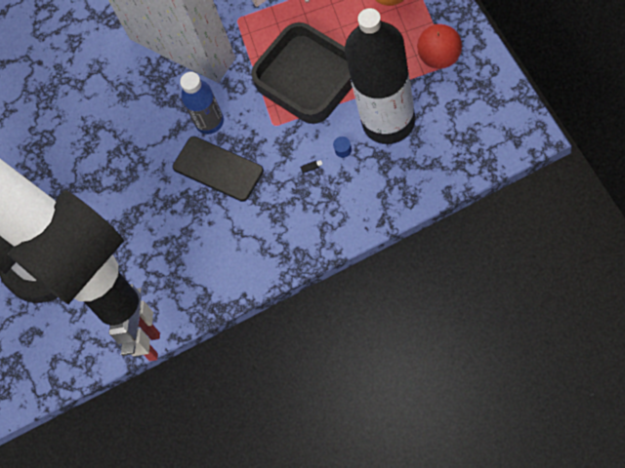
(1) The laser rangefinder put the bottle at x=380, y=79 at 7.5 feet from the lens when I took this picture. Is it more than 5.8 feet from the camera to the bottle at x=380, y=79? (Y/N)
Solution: Y
